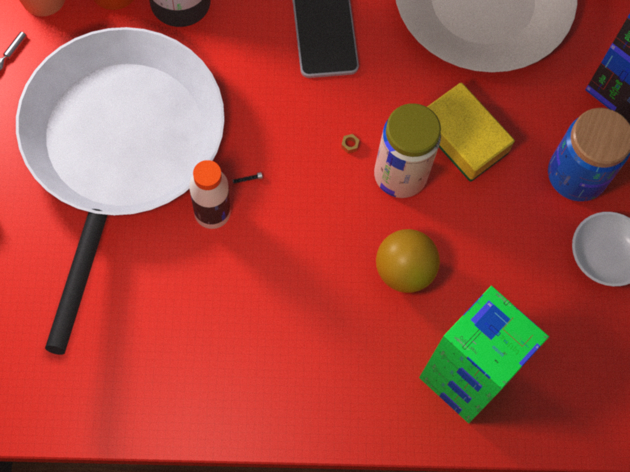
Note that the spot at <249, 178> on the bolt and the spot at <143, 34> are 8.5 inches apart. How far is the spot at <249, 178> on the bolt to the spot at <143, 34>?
8.5 inches
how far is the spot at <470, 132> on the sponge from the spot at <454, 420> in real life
13.2 inches
